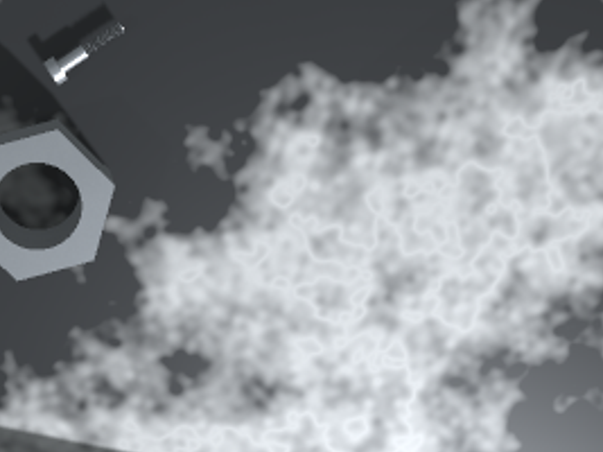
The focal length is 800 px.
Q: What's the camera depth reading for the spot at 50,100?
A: about 22.3 cm
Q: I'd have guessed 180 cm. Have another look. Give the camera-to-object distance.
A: about 22.3 cm
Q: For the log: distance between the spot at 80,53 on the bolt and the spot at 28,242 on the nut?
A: about 5.6 cm
